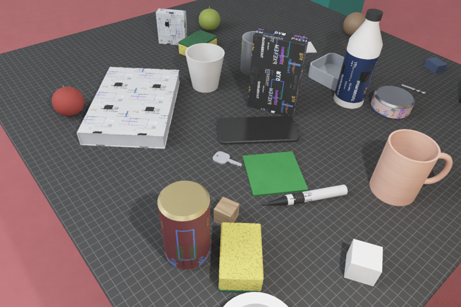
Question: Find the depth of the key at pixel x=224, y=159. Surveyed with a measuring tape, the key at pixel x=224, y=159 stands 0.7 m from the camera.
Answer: 0.7 m

